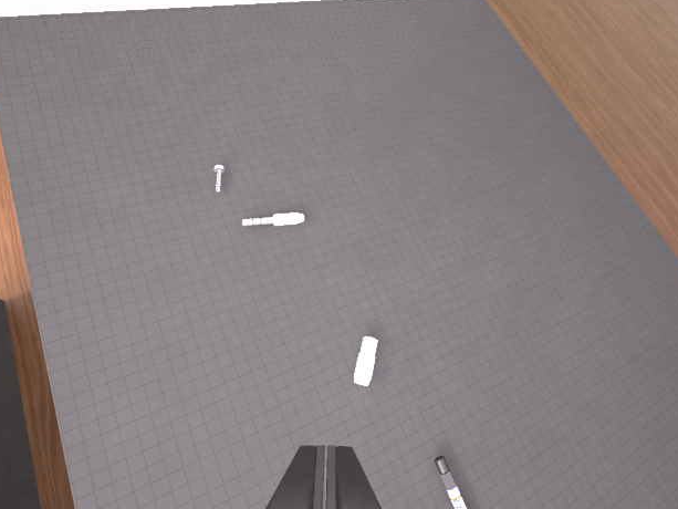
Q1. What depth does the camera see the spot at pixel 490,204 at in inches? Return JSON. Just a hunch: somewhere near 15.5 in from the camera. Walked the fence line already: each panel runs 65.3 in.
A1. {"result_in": 18}

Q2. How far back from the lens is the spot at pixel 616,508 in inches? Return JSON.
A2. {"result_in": 13.7}

